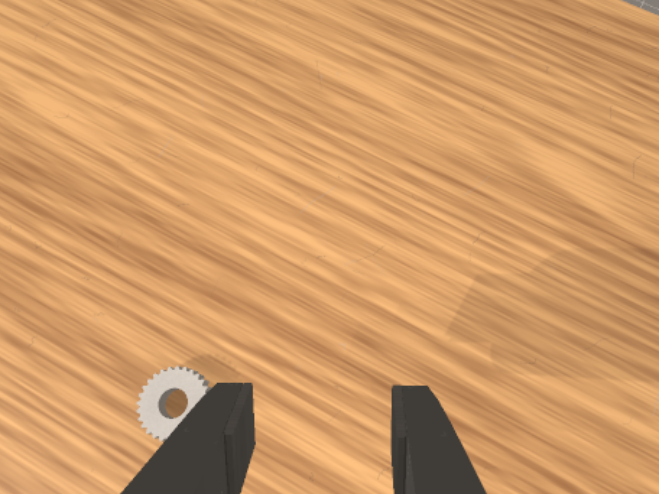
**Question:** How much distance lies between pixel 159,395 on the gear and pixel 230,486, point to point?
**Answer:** 0.076 metres

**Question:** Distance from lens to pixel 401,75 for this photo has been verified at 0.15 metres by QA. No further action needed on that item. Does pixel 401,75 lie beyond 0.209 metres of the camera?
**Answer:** no

